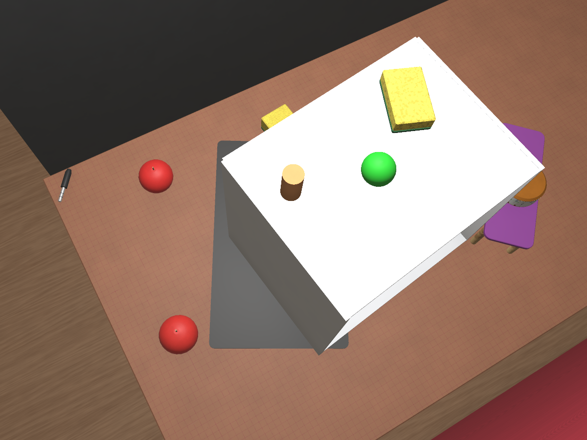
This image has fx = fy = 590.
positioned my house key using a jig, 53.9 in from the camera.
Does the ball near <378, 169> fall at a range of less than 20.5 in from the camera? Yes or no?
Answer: No
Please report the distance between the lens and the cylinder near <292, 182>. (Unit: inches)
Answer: 29.9
